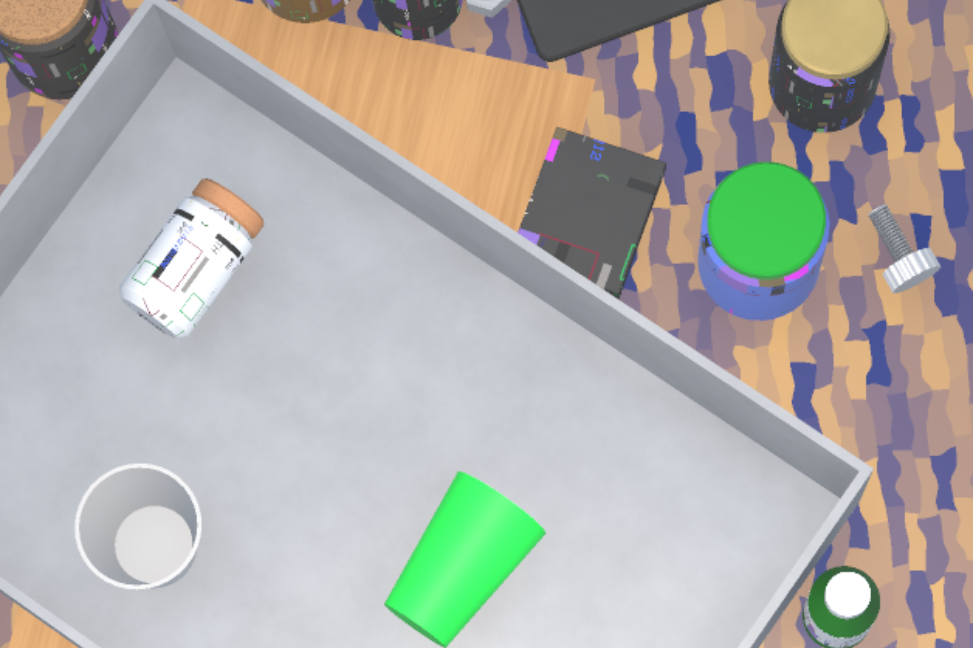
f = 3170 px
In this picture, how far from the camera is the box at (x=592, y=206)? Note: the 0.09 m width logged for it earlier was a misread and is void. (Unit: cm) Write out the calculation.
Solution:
True span ≈ 8.2 cm
Edges: (534, 191), (642, 230)
Span in the image = √((642 − 534)² + (230 − 191)²) = 115 px
Depth = focal length × true span ÷ span in the image = 3170 × 8.2 ÷ 115 = 226.0 cm
